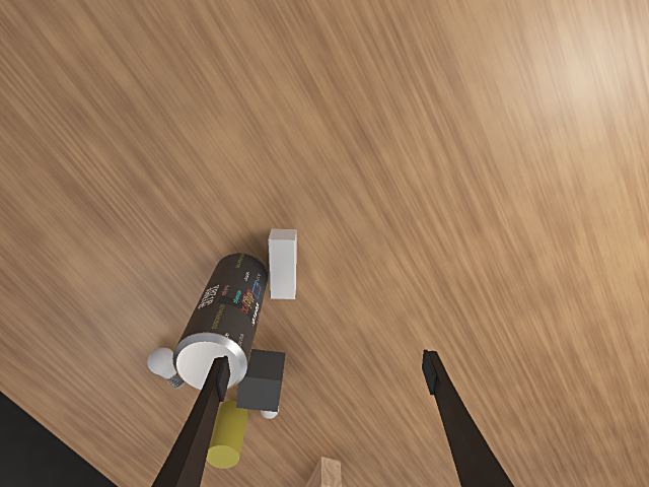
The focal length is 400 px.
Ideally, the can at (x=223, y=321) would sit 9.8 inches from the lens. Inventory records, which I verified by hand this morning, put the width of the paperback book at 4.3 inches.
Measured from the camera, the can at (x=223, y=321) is 11.5 inches away.
